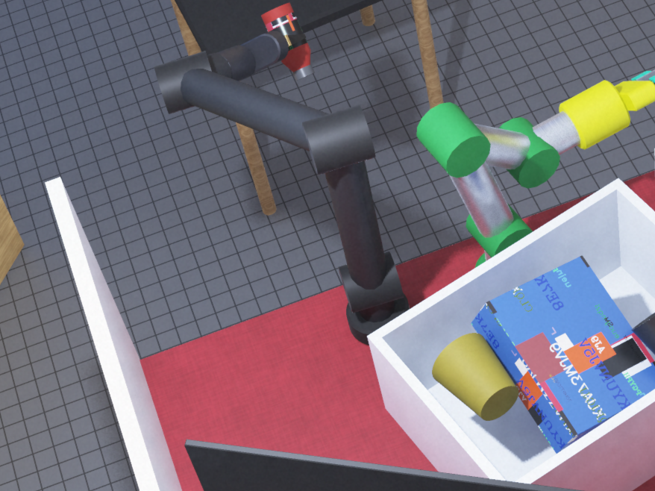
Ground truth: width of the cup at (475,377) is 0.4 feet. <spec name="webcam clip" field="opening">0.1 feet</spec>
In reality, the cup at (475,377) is 0.4 feet wide.
